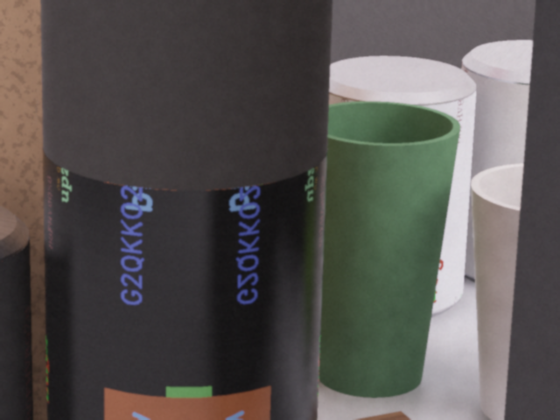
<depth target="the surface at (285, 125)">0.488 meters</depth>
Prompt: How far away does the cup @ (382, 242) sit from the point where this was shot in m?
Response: 0.676 meters

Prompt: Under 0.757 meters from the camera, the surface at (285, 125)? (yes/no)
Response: yes

